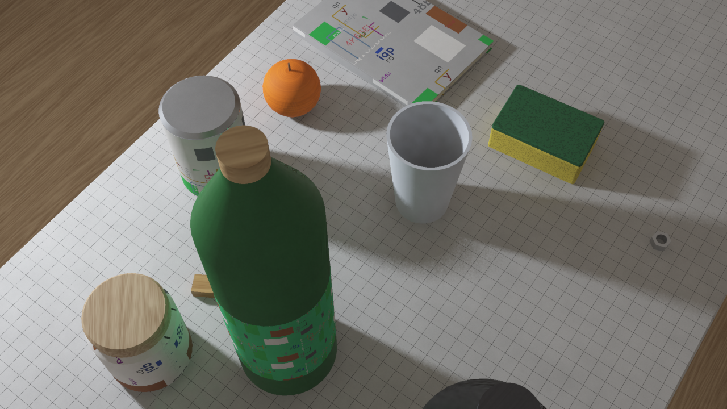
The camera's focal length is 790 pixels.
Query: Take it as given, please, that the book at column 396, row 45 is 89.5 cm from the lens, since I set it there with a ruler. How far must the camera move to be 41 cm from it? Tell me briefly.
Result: That would be 48.5 cm.
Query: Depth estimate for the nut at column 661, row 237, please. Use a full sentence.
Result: Along the camera's viewing axis, the nut at column 661, row 237 is 77.5 cm out.
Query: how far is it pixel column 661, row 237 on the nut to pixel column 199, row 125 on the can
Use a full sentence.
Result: Going straight from pixel column 661, row 237 on the nut to pixel column 199, row 125 on the can covers 45.5 cm.
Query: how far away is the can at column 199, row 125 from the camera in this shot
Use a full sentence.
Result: The distance between the lens and the can at column 199, row 125 is 71.5 cm.
